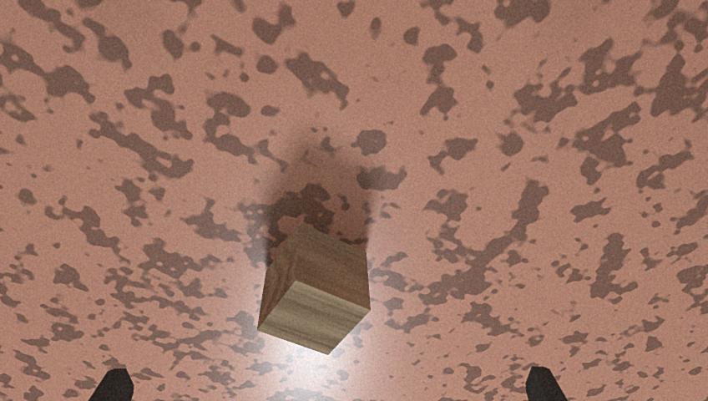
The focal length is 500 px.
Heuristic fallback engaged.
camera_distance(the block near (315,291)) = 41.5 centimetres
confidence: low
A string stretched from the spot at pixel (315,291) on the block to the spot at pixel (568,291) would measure 10.1 centimetres.
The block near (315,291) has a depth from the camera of 14.4 centimetres.
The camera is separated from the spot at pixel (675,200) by 16.1 centimetres.
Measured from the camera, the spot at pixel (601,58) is 13.1 centimetres away.
